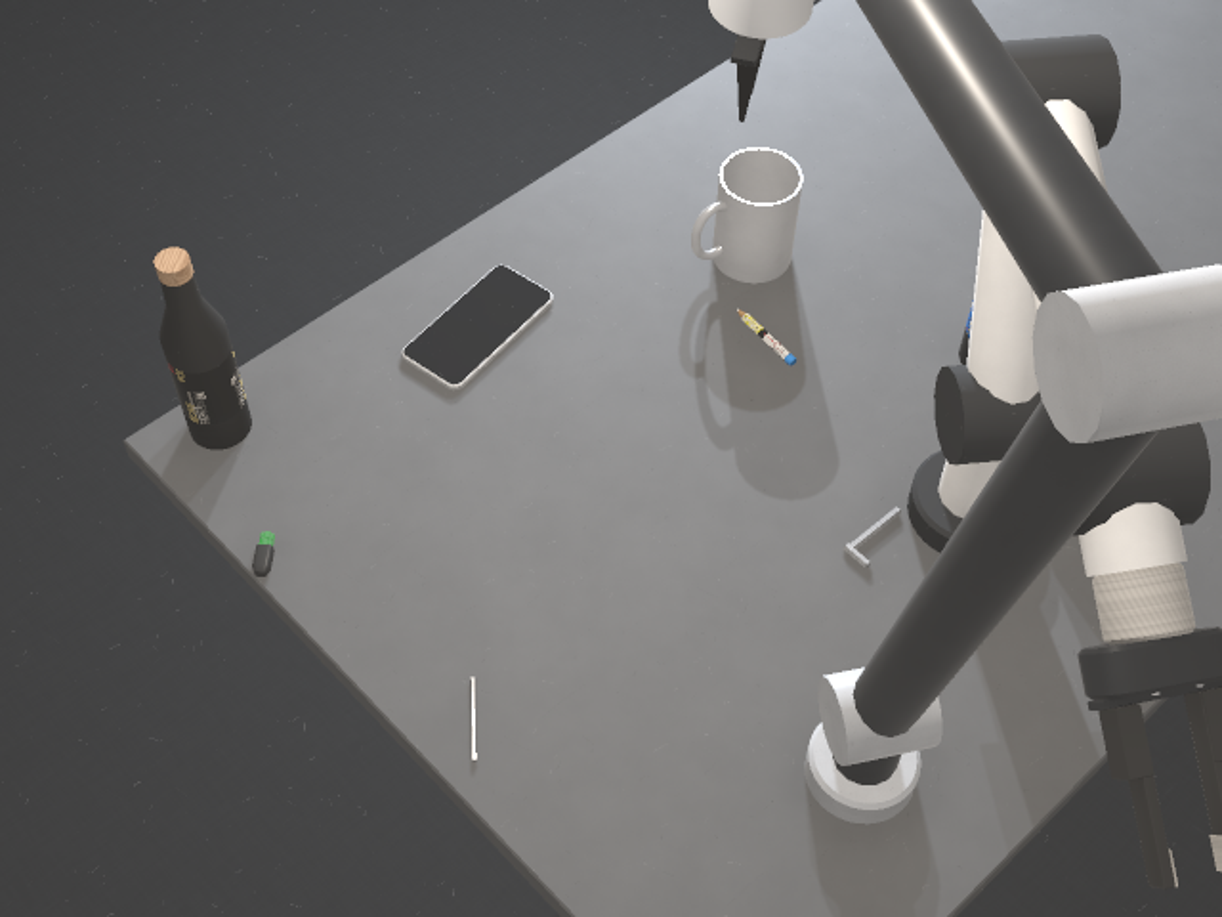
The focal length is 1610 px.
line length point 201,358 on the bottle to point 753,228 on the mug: 1.8 feet
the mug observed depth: 5.3 feet
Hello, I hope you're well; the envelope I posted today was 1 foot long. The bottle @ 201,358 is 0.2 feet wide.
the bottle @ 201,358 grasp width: 0.2 feet
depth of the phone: 5.7 feet
